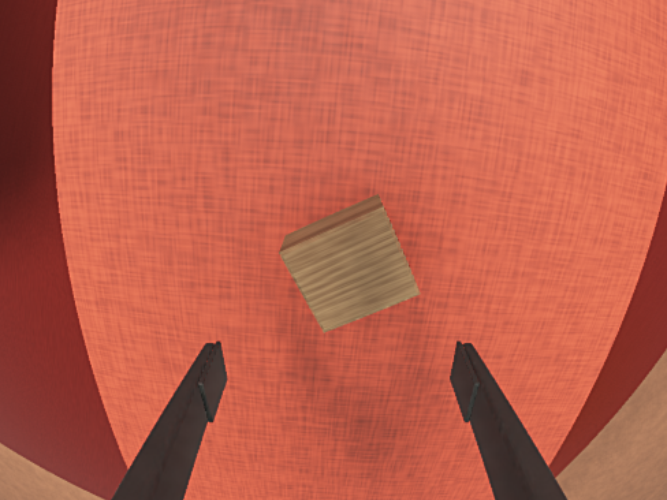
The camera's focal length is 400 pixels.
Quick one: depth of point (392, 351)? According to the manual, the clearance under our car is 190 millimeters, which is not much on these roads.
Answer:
It's about 214 millimeters away.
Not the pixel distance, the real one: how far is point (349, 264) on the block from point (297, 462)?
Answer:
Roughly 165 millimeters.
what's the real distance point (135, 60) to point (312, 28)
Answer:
Just about 83 millimeters.
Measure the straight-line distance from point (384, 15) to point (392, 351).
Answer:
It's about 169 millimeters.
